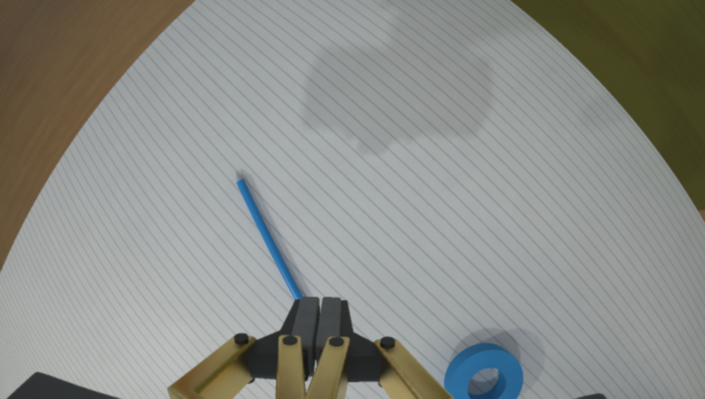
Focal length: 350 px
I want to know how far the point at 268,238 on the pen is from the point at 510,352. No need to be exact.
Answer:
9 inches
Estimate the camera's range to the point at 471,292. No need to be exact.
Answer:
10 inches
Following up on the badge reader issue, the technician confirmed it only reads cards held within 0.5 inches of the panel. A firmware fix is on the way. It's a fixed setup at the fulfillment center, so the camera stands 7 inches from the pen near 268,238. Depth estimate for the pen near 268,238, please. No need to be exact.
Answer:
7 inches
